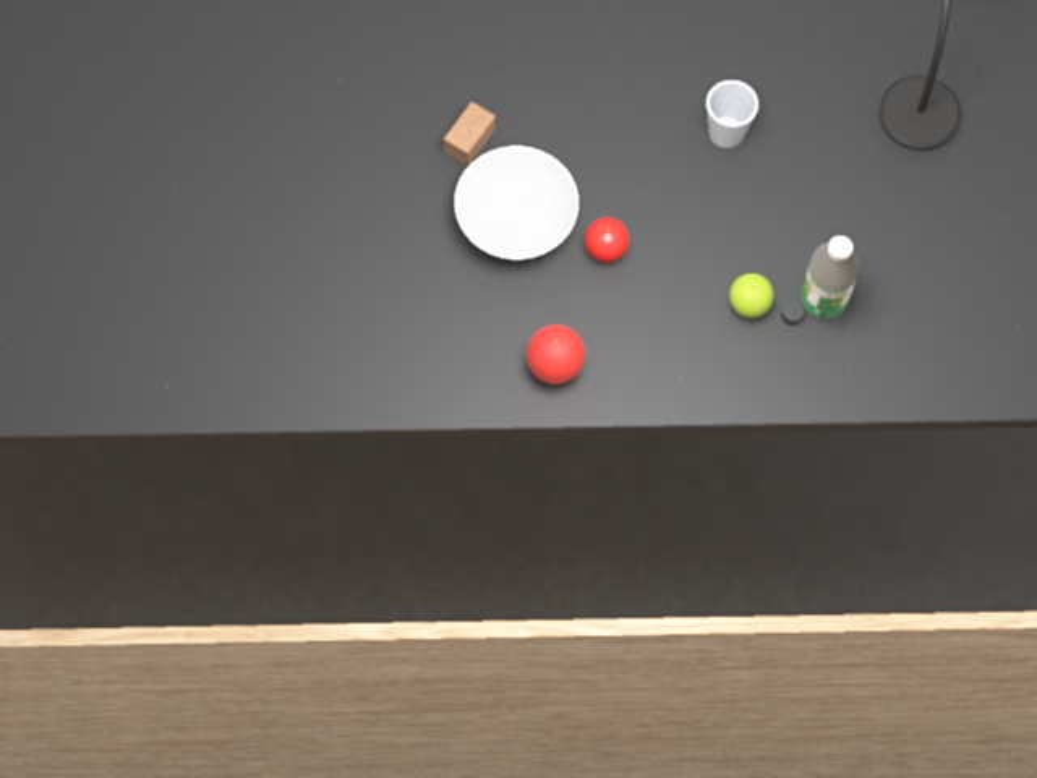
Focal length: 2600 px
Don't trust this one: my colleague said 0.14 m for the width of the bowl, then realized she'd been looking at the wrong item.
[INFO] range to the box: 3.61 m
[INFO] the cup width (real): 0.07 m
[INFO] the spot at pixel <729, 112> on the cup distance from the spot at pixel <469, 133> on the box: 0.37 m
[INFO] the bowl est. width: 0.17 m
